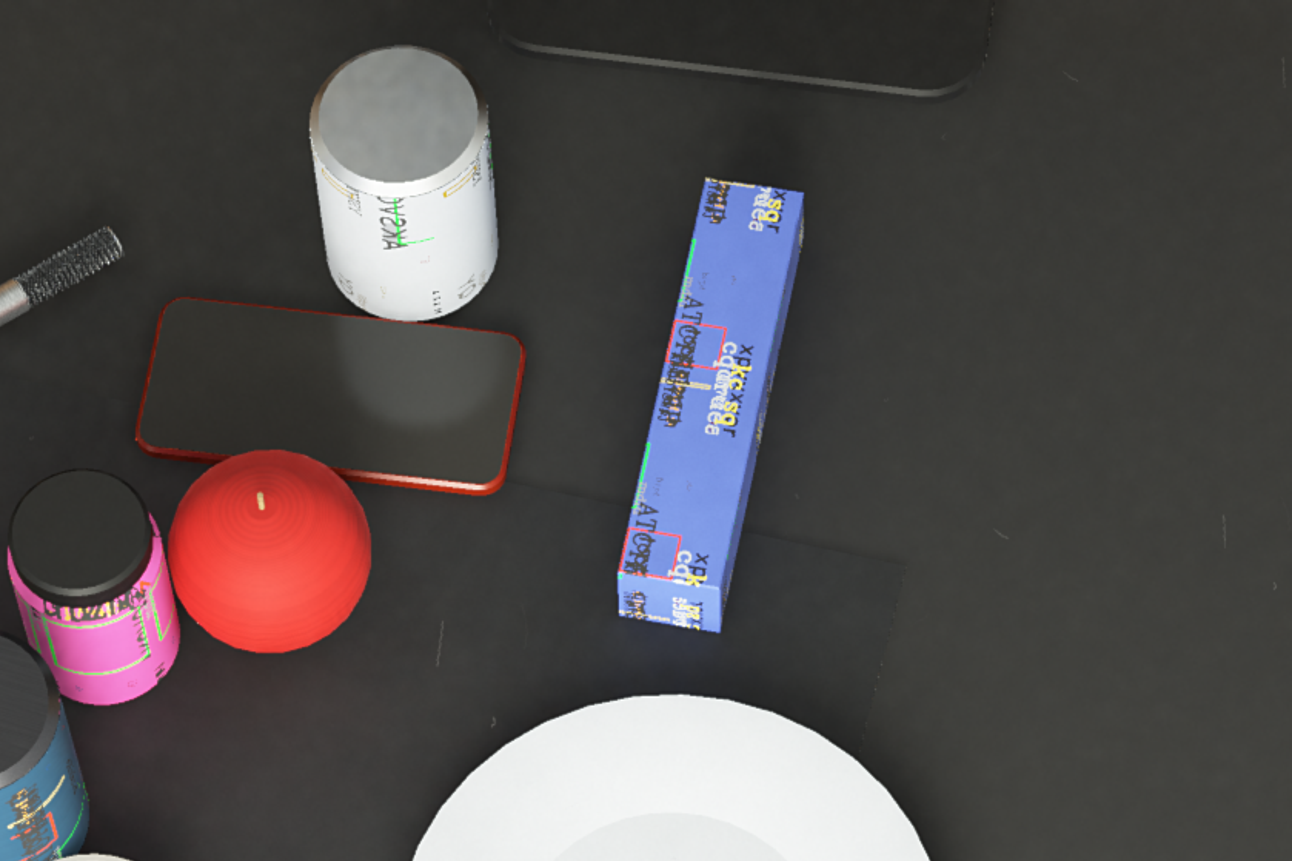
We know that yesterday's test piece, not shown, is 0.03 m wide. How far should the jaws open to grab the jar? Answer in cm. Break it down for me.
Depth: about 198.1 cm
Edges: (19, 605), (165, 568)
Apparent span = sqrt((165 - 19)^2 + (605 - 568)^2) = 151 px
Focal length: about 4950 px
Physical span = depth * apparent span / focal length = 198.1 * 151 / 4950 = 6.0 cm
